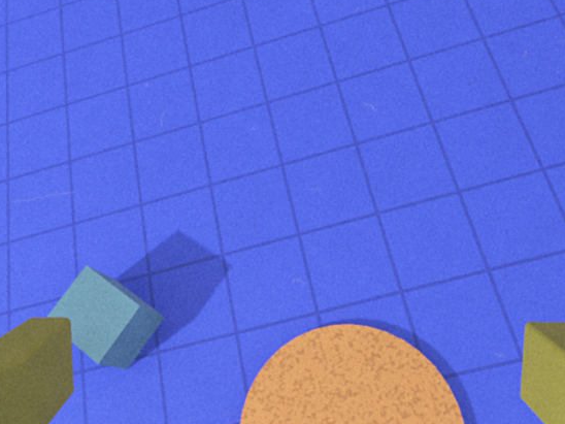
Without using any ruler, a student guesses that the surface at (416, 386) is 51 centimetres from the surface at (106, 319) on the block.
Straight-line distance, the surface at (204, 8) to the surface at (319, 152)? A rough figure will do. roughly 13 centimetres
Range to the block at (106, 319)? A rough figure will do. roughly 25 centimetres
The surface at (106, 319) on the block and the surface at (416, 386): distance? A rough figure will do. roughly 14 centimetres
